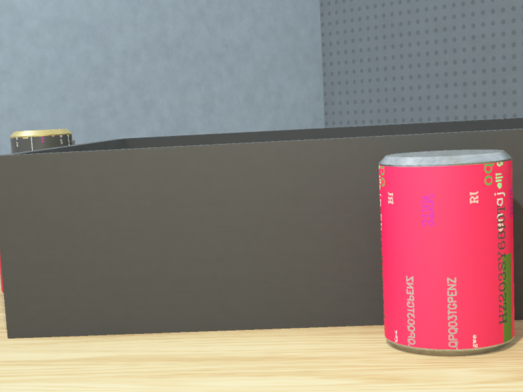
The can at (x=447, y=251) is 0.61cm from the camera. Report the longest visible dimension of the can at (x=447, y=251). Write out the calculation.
0.61cm can't be right, so I'll go by the picture.
Distance ≈ 49.9 cm
Endpoints: (445, 151), (451, 356)
Span in the image = √((451 − 445)² + (356 − 151)²) = 205 px
Focal length ≈ 920 px
Physical span = distance × span in the image ÷ focal length = 49.9 × 205 ÷ 920 = 11.1 cm
